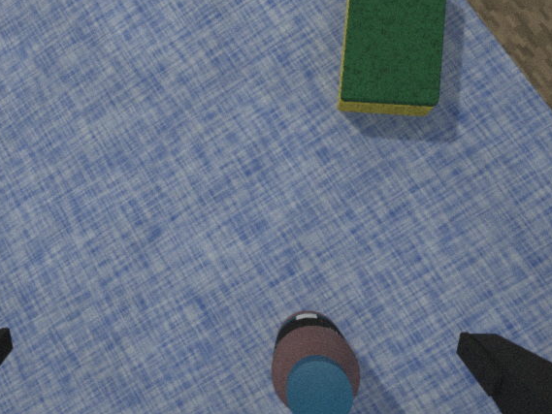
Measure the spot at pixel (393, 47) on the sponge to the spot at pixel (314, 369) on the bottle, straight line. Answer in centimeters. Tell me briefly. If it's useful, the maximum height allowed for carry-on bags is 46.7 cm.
Around 22.6 cm.
